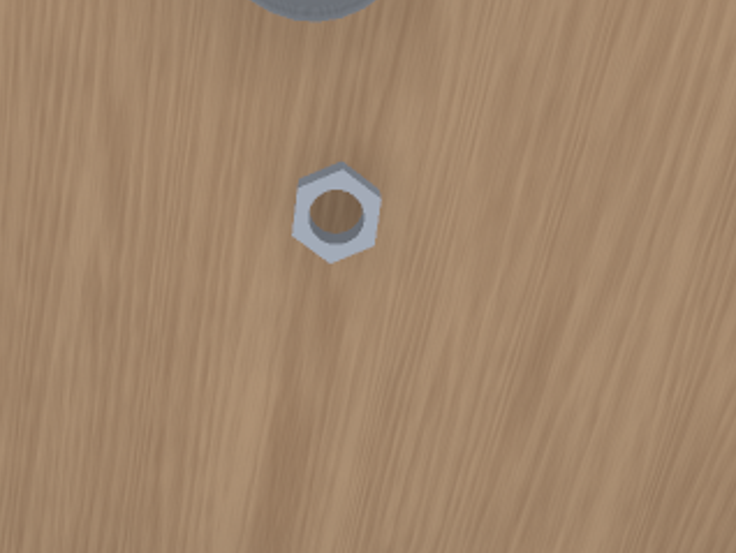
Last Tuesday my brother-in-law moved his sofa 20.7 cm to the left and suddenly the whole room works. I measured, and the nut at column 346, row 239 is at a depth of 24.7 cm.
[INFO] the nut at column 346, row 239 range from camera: 24.7 cm
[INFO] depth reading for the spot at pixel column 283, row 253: 25.5 cm
